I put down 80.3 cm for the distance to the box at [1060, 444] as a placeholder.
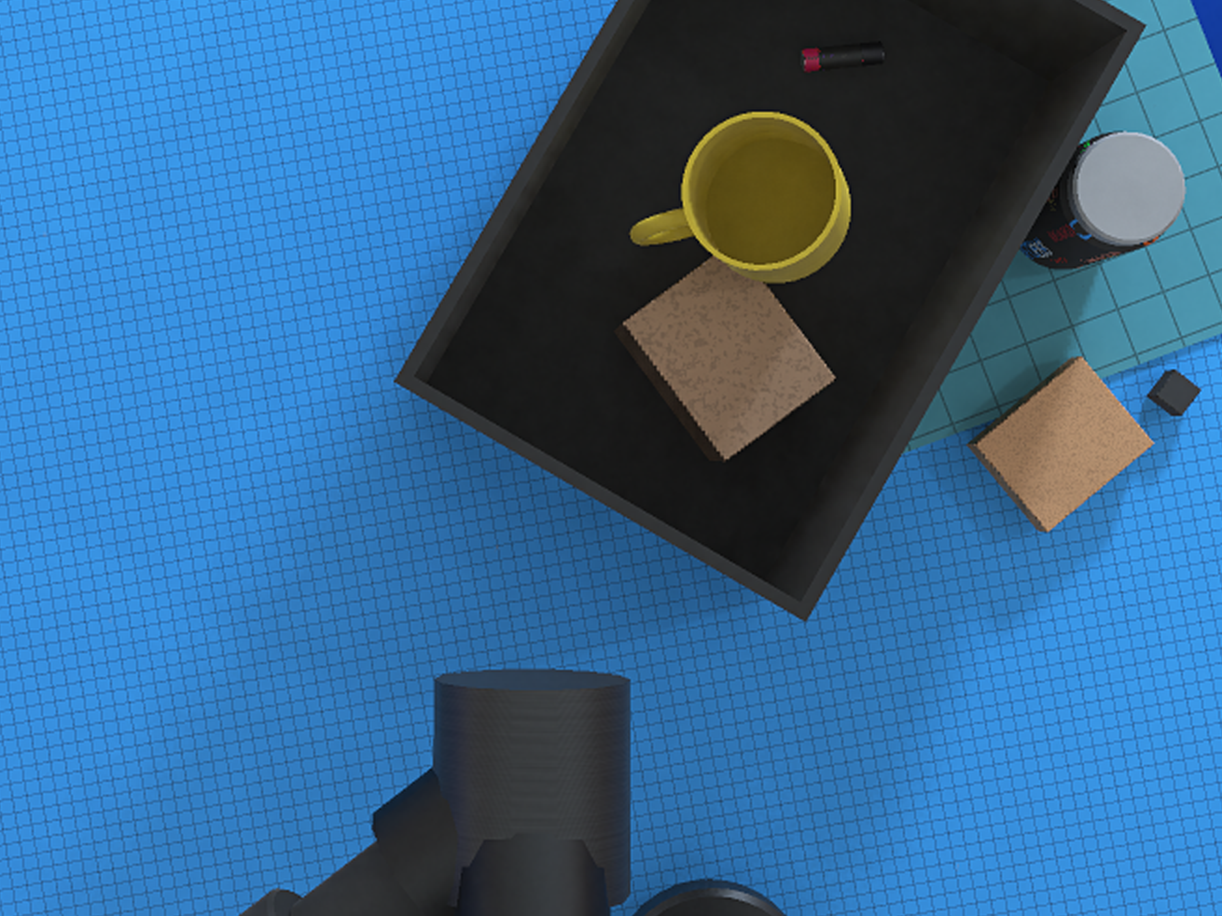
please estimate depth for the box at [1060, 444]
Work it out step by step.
True span ≈ 8.9 cm
Edge pixels: (1004, 490), (1114, 398)
Span in pixels = sqrt((1114 - 1004)^2 + (490 - 398)^2) = 143 px
Focal length ≈ 2130 px
Distance from the camera = focal length * true span / span in pixels = 2130 * 8.9 / 143 = 132.6 cm
